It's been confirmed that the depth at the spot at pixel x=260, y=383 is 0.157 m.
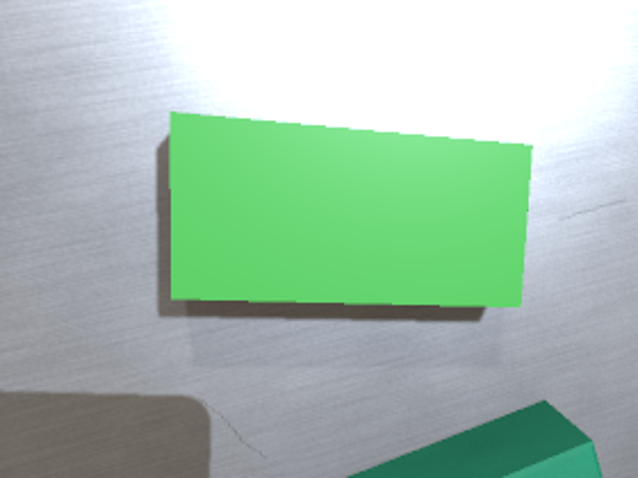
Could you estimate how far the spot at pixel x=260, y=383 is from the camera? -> 0.157 m
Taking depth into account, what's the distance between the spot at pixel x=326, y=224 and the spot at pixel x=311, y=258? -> about 0.006 m
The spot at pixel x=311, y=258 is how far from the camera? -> about 0.136 m
